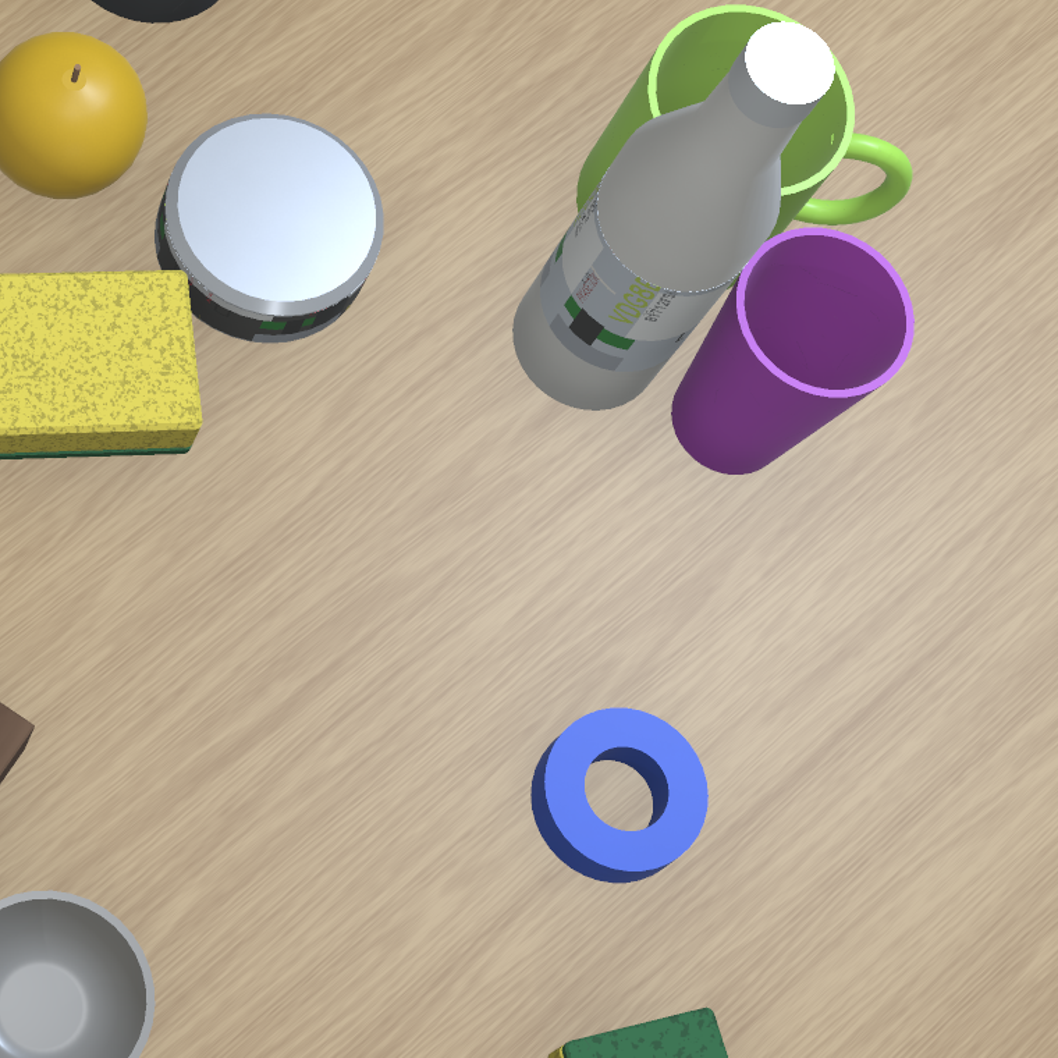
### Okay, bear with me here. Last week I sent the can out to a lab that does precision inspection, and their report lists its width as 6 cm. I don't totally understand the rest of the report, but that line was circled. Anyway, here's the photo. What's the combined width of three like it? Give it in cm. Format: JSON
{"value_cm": 18}

